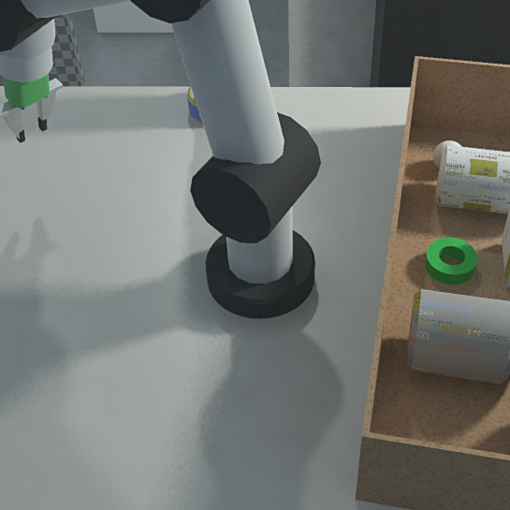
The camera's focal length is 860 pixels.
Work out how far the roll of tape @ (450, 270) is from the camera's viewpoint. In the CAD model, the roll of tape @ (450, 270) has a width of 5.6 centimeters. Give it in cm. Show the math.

Real size ≈ 5.6 cm (given)
Edge pixels: (425, 261), (476, 261)
Apparent size = 476 - 425 = 51 px
Depth = focal length · real size / apparent size = 860 · 5.6 / 51 = 94.4 cm
